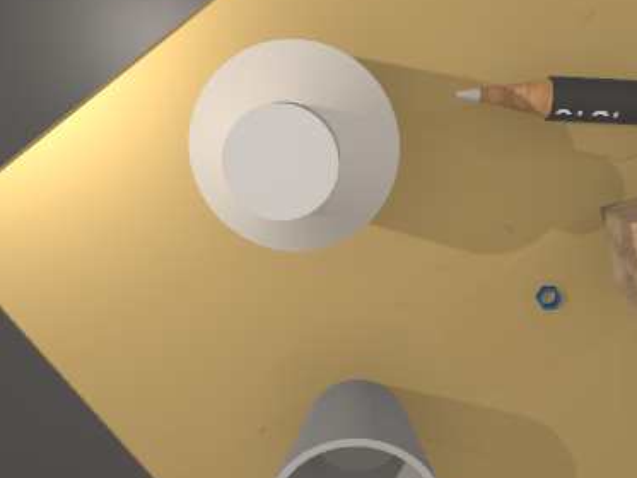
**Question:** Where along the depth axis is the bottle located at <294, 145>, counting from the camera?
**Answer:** Approximately 204 millimeters.

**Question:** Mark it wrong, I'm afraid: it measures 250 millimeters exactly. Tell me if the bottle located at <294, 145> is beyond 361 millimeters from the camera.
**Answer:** nope

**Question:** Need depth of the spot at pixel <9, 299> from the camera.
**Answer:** Depth: 445 millimeters.

